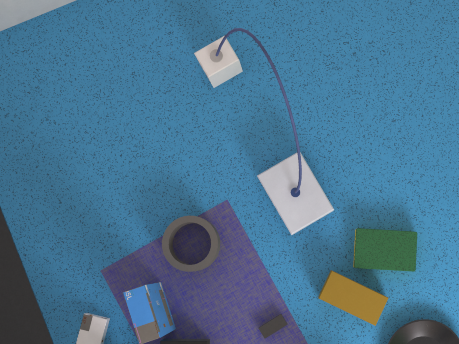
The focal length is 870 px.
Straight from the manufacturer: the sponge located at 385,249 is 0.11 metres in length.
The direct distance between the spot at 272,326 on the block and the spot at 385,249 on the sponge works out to 0.24 metres.
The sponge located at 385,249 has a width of 0.07 metres.
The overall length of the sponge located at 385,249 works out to 0.11 metres.
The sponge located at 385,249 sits 1.53 metres from the camera.
